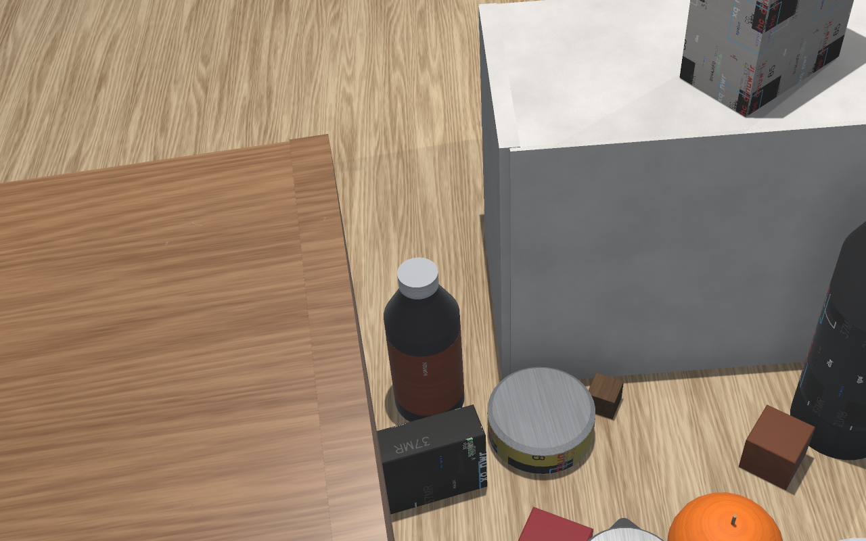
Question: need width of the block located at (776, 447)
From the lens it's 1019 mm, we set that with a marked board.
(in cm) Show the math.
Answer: Depth = 101.9 cm (from the question)
Edge pixels: (750, 433), (802, 459)
Apparent span = sqrt((802 - 750)**2 + (459 - 433)**2) = 58 px
Focal length ~ 1080 px
Actual span = depth * apparent span / focal length = 101.9 * 58 / 1080 = 5.5 cm
